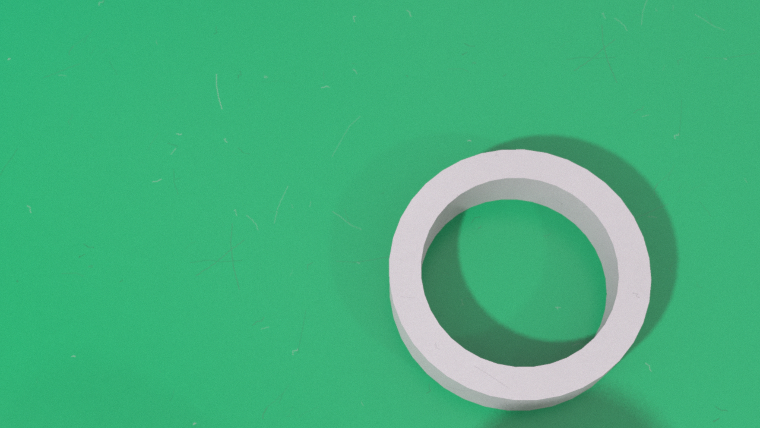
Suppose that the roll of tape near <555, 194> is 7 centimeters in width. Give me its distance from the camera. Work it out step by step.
Actual size ~ 7.0 cm (given)
Edge pixels: (389, 279), (651, 279)
Apparent size = 651 - 389 = 262 px
Focal length ~ 1020 px
Depth = focal length * actual size / apparent size = 1020 * 7.0 / 262 = 27.3 cm
